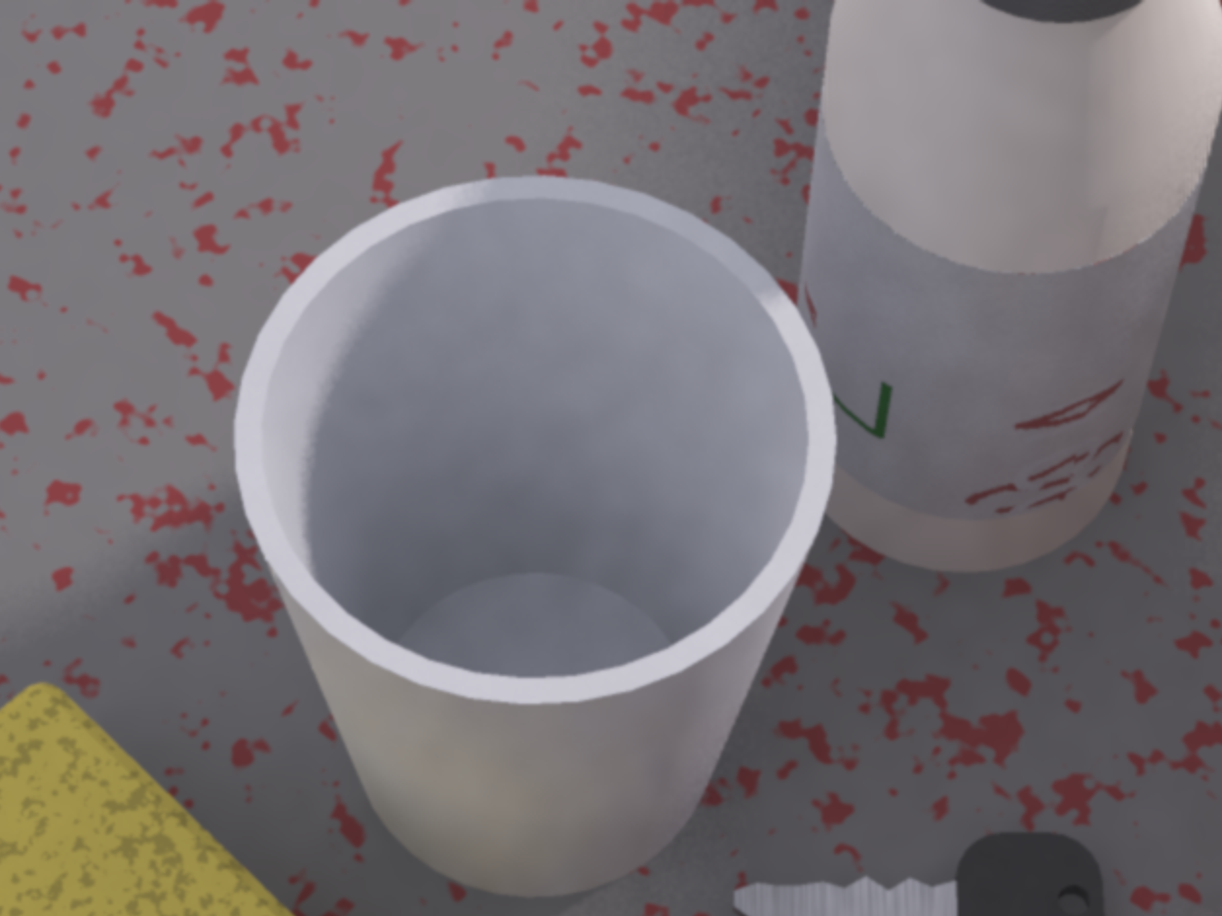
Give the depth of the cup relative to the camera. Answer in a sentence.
The range from the camera to the cup is 51.8 cm.
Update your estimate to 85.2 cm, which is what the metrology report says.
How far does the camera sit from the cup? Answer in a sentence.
Along the camera's viewing axis, the cup is 85.2 cm out.
